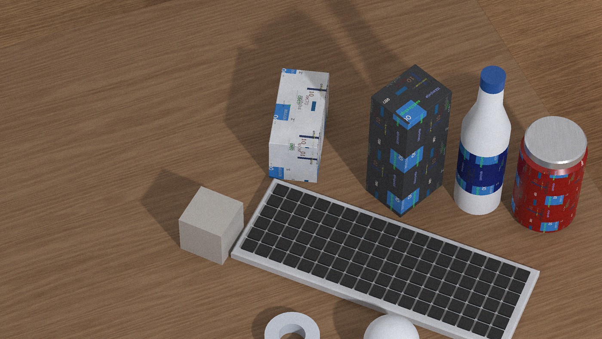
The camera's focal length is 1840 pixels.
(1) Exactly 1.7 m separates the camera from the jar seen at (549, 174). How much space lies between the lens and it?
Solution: 1.7 m.
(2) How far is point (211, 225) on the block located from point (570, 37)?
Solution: 1.2 m.
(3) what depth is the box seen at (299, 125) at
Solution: 1.8 m.
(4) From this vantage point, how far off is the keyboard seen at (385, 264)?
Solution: 1.7 m.
